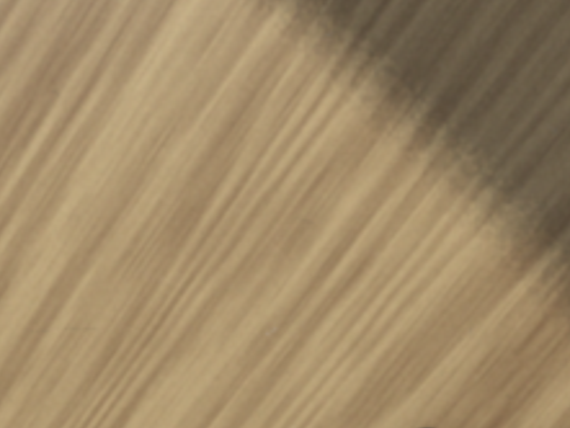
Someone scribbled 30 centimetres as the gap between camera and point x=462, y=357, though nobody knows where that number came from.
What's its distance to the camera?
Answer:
25 centimetres.
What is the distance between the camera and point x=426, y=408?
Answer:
The camera is 26 centimetres from point x=426, y=408.
